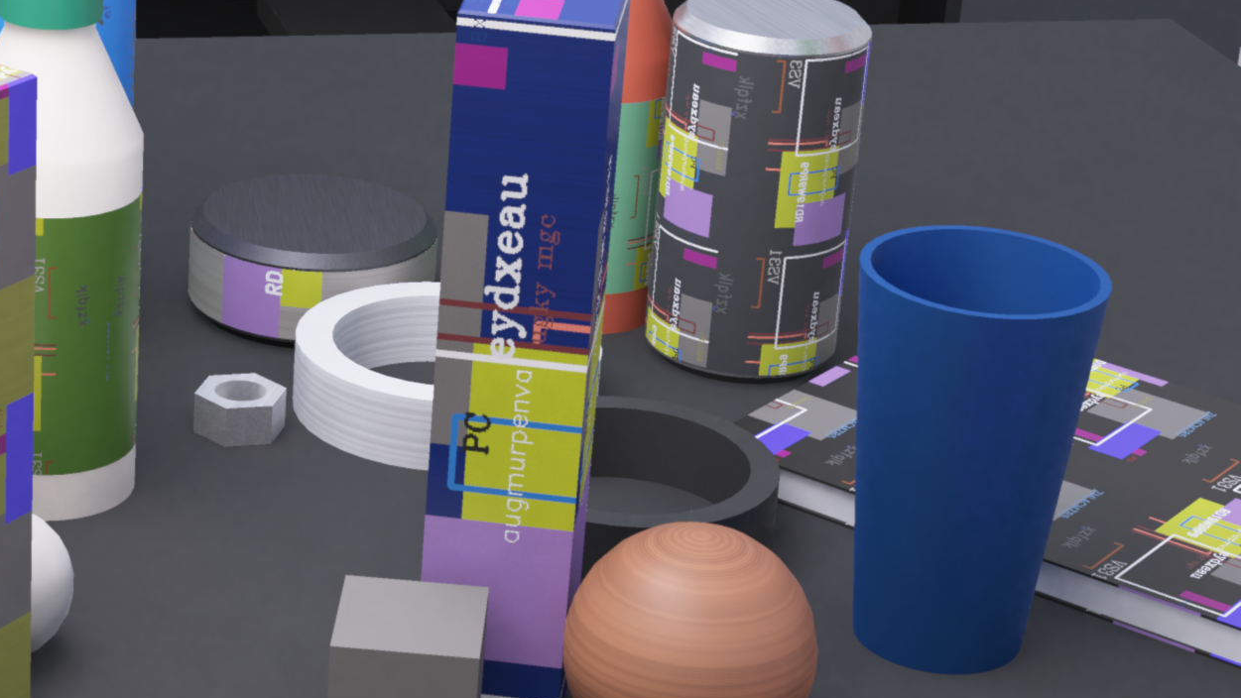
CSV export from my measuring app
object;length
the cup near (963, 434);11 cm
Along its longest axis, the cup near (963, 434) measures 11 cm.
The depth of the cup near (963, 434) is 78 cm.
